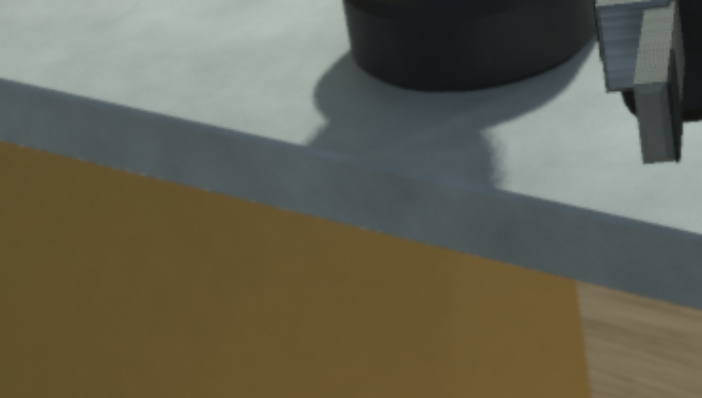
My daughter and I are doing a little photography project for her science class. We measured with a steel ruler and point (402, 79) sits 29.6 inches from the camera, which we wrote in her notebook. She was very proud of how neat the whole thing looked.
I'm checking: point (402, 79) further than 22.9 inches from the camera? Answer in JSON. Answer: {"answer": true}
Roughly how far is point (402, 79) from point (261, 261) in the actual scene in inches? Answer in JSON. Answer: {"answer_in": 15.2}
